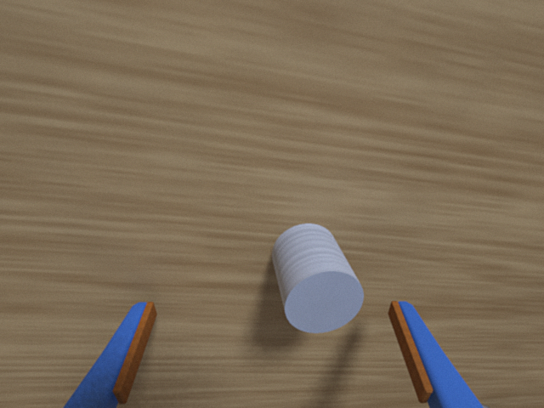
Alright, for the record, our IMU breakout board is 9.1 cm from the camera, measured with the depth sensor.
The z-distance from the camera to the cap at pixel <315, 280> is 8.5 cm.
